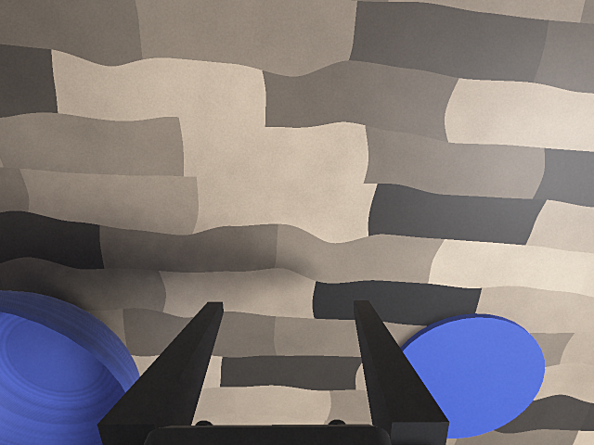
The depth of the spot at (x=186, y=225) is 19.5 cm.
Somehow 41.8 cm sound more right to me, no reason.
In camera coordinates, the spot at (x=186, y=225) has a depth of 19.5 cm.
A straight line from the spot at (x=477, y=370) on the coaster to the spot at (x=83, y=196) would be 25.2 cm long.
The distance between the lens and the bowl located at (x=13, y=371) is 22.6 cm.
